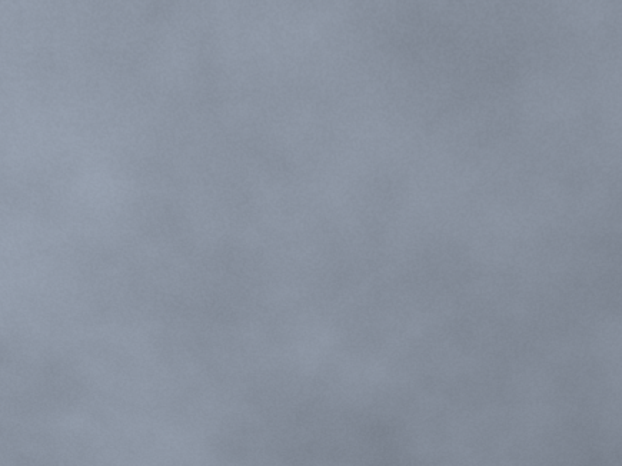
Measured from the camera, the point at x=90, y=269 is 26 centimeters away.
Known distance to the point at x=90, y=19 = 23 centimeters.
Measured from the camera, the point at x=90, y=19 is 23 centimeters away.
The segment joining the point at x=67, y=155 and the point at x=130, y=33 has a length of 4 centimeters.
